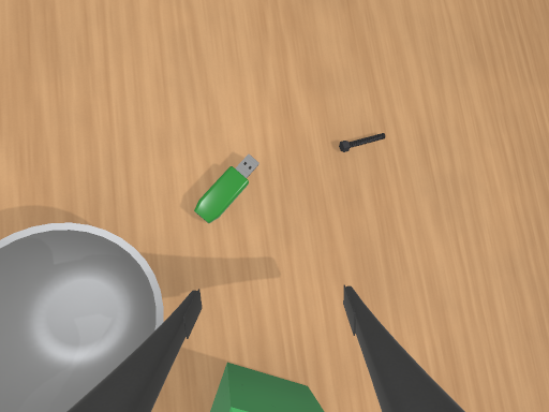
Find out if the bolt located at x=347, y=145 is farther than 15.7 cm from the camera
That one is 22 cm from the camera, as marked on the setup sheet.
yes
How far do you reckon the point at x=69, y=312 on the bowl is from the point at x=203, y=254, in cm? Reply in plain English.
I get 8.3 cm.
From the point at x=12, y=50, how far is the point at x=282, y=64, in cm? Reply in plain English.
It comes to 18.1 cm.
